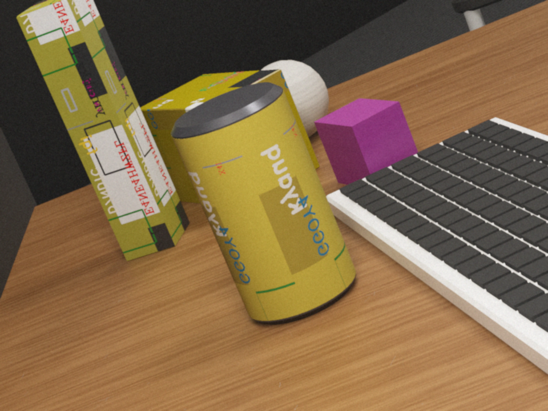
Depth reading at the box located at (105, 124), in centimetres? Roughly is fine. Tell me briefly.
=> It's roughly 94 centimetres from the lens.
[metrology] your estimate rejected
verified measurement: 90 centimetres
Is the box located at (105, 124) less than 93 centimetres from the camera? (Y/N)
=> Y
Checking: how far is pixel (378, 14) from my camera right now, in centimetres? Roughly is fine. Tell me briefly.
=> The depth is 501 centimetres.
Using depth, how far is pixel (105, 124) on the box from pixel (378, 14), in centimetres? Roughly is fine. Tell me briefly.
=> 419 centimetres
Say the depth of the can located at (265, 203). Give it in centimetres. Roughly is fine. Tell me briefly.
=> That's 69 centimetres.
